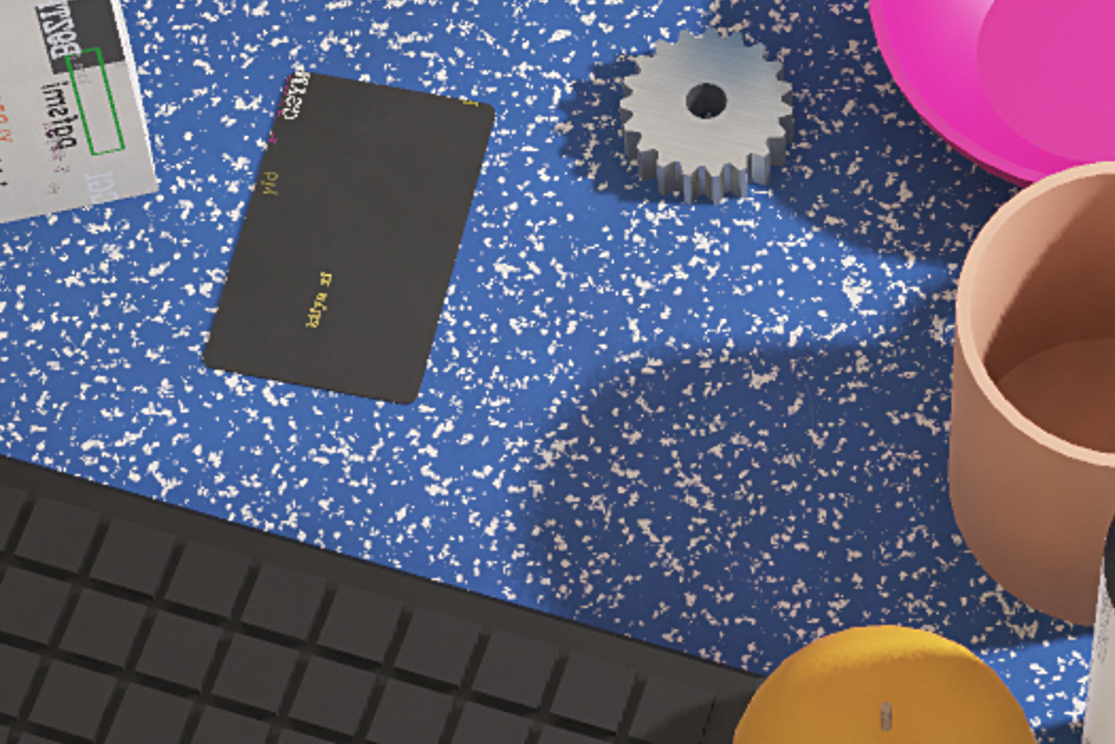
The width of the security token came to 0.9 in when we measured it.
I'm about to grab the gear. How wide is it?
1.6 in.
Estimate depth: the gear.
45.7 in.
